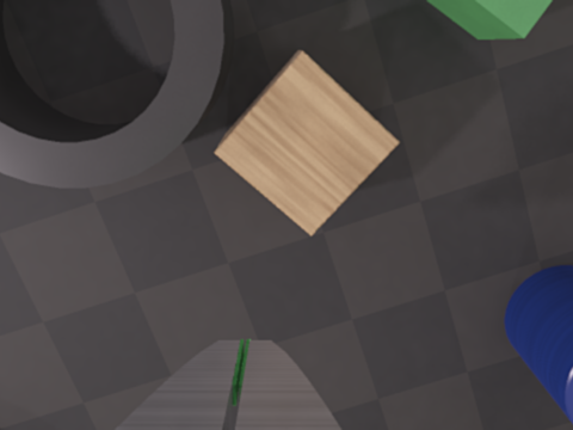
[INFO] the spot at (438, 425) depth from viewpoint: 292 mm
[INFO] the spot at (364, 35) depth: 240 mm
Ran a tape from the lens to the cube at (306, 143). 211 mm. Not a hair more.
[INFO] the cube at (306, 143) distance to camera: 211 mm
